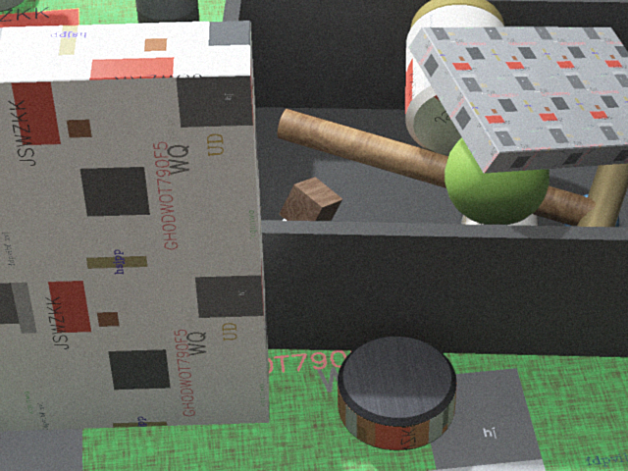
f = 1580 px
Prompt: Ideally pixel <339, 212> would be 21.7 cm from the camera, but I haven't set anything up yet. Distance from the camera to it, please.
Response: 129.7 cm

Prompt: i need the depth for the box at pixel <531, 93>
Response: 115.3 cm

